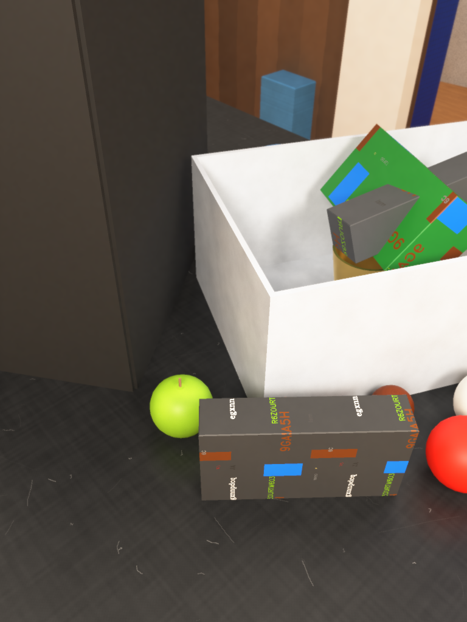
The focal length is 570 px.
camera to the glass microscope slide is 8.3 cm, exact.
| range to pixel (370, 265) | 70.4 cm |
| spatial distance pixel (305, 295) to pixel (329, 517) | 19.4 cm |
